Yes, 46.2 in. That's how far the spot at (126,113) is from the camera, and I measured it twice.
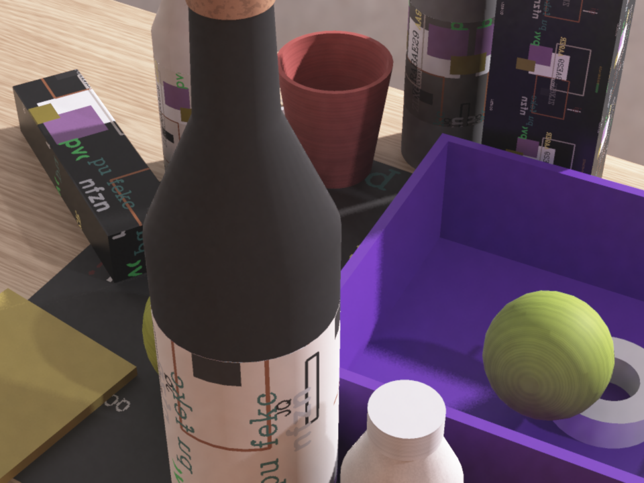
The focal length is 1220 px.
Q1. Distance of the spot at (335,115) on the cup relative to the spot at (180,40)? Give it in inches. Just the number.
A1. 5.7

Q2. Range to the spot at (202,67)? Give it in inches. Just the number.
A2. 22.1

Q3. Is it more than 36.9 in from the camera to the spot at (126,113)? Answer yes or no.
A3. yes

